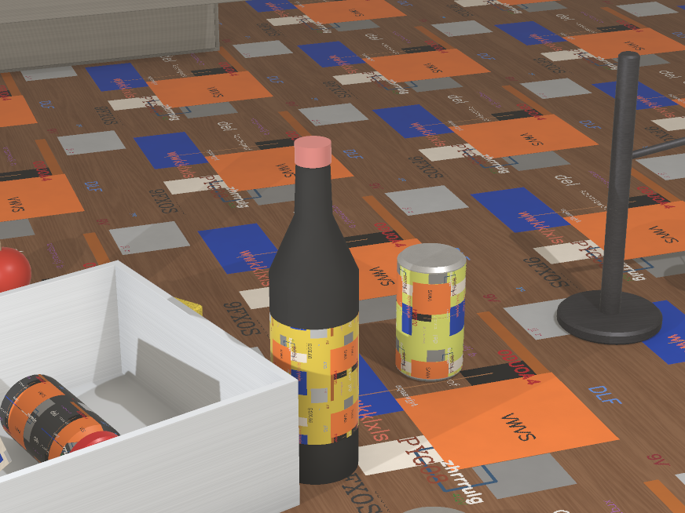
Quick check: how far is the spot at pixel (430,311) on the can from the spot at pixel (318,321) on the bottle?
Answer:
0.22 m
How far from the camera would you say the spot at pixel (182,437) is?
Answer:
1.23 m
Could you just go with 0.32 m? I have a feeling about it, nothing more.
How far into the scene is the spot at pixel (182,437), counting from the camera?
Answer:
1.23 m
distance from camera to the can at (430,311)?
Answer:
1.5 m
